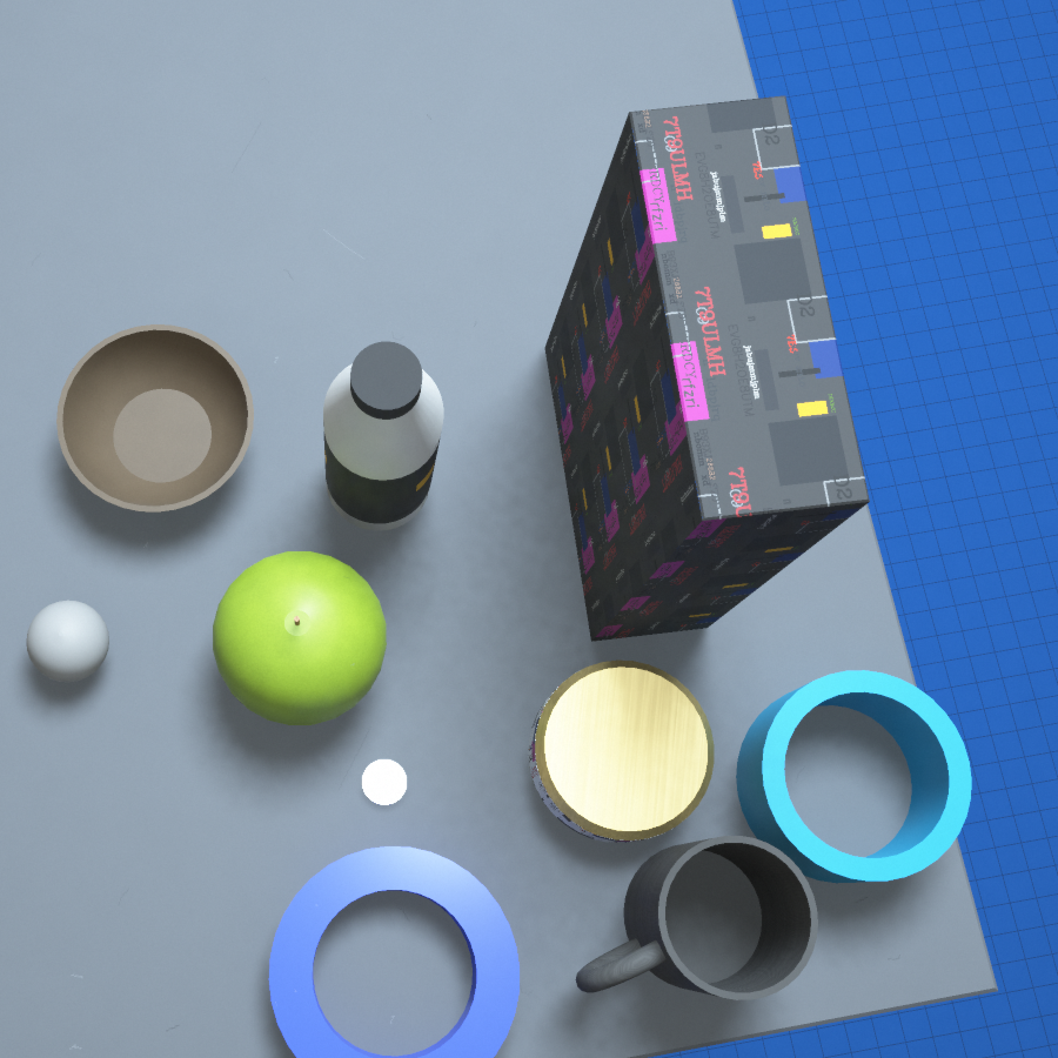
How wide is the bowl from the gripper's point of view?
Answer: 3.8 inches
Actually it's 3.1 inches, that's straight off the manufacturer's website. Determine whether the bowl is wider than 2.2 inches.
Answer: Yes
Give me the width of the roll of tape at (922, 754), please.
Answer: 3.4 inches
